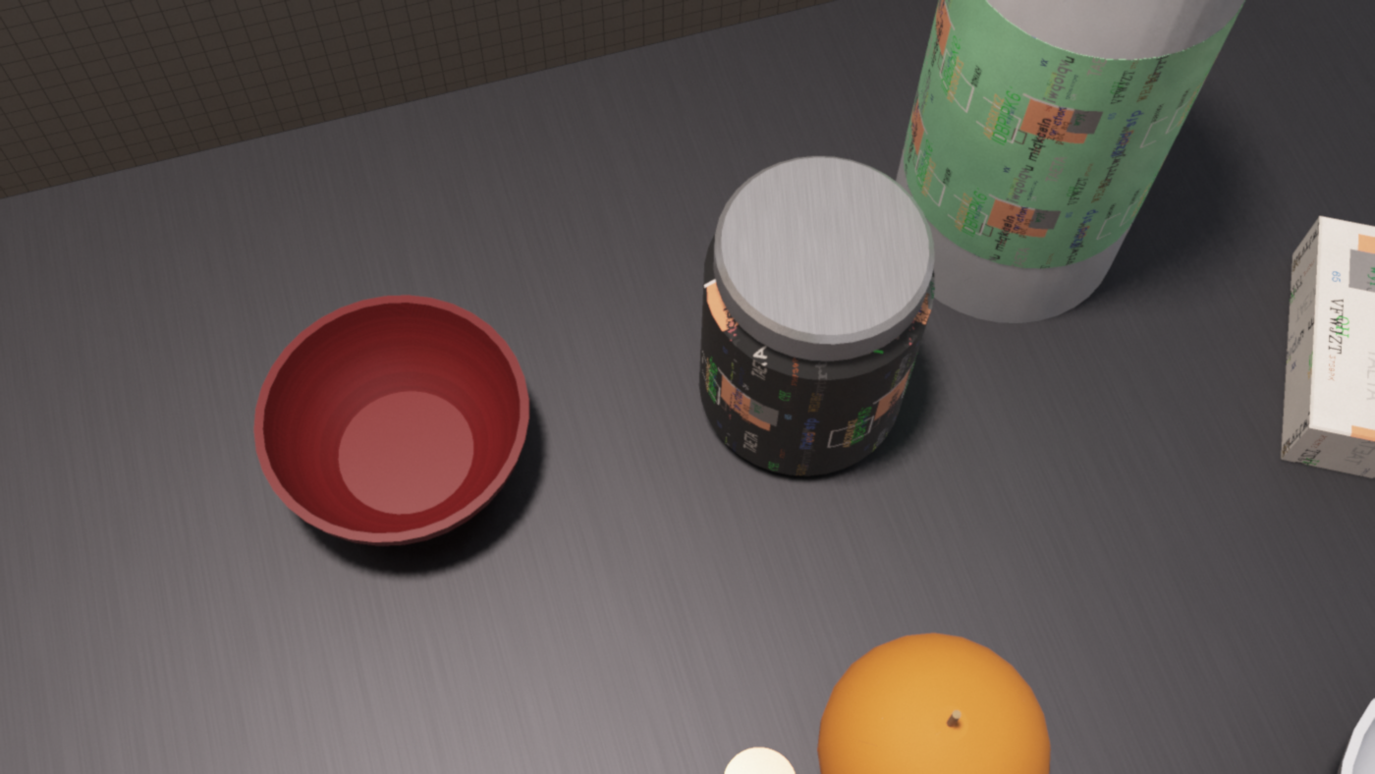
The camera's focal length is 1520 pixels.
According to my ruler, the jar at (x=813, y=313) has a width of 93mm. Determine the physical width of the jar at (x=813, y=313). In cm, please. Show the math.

Physical size ~ 9.3 cm (as stated)
Answer: 9.3 cm
